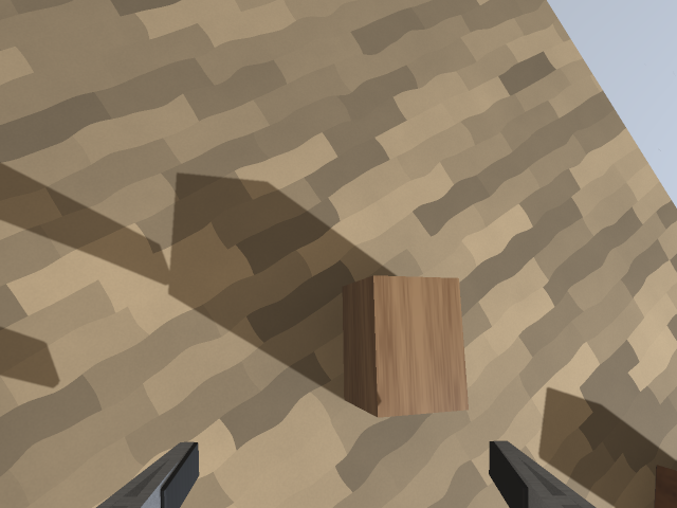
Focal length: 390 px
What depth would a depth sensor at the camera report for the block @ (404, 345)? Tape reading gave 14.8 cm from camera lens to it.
14.8 cm

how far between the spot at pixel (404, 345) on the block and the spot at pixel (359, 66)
15.2 cm

